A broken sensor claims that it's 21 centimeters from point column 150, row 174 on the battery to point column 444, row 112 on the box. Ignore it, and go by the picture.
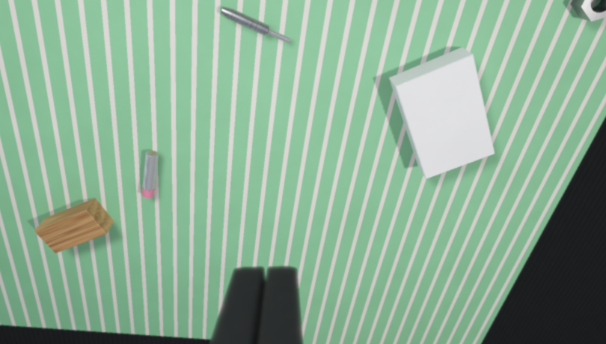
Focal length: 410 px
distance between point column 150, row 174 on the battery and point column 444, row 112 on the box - 24.8 centimeters
